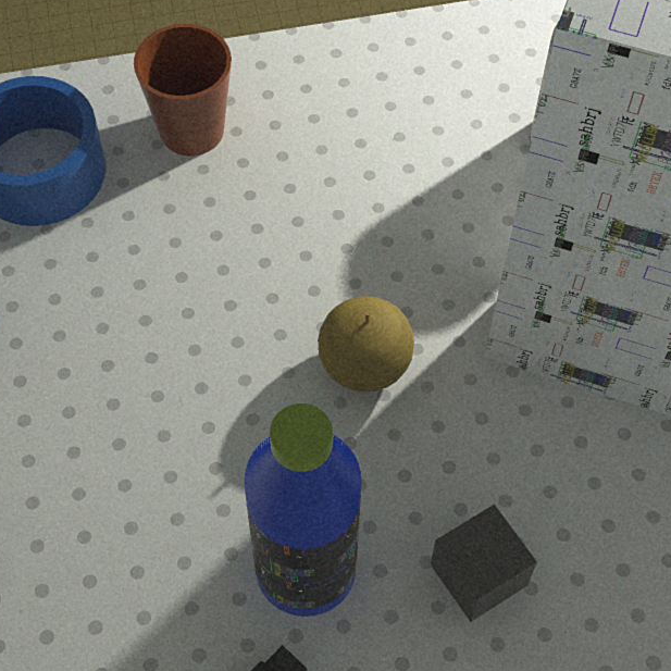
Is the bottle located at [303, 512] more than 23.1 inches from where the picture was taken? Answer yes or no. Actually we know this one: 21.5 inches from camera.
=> no
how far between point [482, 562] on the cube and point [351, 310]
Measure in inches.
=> roughly 5.6 inches
